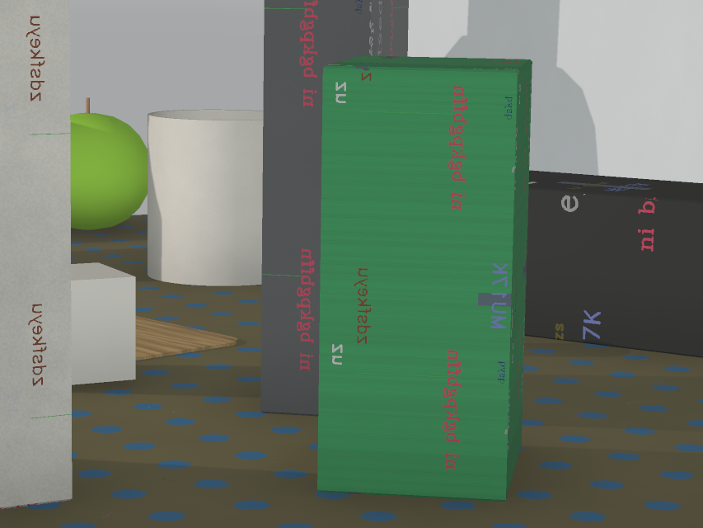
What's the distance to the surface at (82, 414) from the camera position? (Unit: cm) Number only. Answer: 78.3
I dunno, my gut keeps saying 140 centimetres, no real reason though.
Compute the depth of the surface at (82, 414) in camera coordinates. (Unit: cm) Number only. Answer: 78.3
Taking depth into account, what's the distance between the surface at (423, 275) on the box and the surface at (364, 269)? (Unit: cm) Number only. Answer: 1.9
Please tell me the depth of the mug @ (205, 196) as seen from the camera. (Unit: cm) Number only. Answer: 109.4
